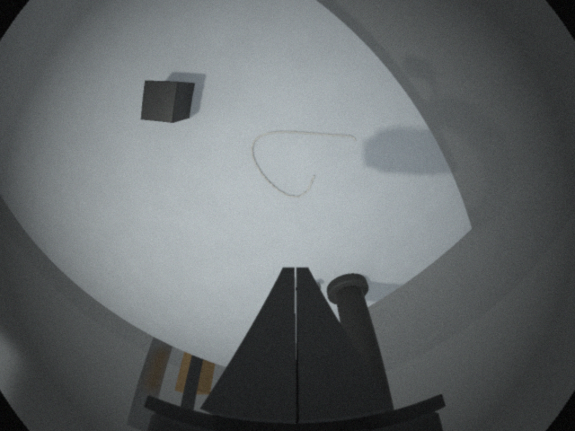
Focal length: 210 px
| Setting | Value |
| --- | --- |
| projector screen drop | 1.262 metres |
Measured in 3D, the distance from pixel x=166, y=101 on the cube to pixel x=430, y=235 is 0.487 metres.
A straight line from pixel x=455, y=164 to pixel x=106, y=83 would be 1.547 metres long.
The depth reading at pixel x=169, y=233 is 0.341 metres.
